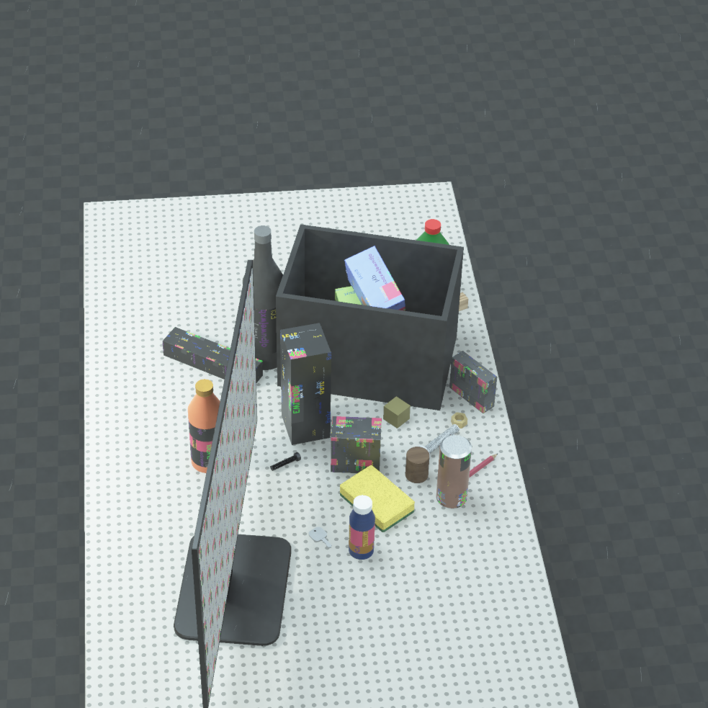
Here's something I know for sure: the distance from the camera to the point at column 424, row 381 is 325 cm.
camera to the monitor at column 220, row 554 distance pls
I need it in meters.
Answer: 2.72 m
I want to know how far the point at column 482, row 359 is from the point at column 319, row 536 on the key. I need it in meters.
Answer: 0.54 m
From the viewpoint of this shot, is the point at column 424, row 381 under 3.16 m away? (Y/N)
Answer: N
